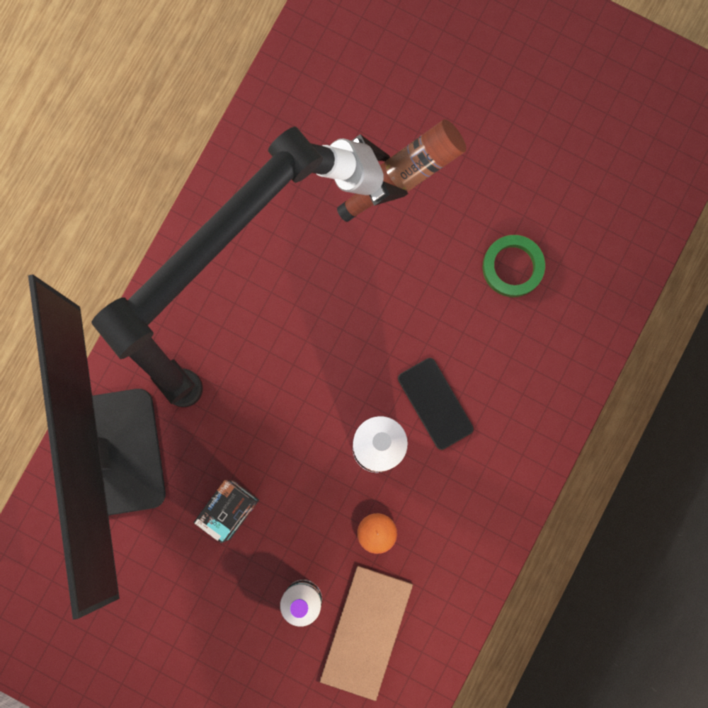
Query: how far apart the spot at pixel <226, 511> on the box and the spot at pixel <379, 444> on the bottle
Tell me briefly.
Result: ~1 ft
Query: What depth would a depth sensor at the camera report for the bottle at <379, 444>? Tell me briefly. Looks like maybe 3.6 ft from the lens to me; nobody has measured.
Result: 6.1 ft from the camera.
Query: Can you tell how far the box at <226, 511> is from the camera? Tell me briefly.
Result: 6.5 ft, roughly.
